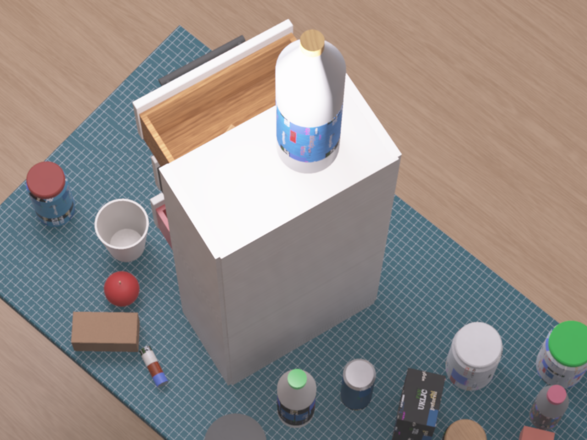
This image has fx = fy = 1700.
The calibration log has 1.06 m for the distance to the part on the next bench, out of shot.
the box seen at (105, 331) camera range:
2.84 m
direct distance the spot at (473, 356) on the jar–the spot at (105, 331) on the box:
0.61 m
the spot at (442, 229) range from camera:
3.67 m
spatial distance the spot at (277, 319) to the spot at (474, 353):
0.33 m
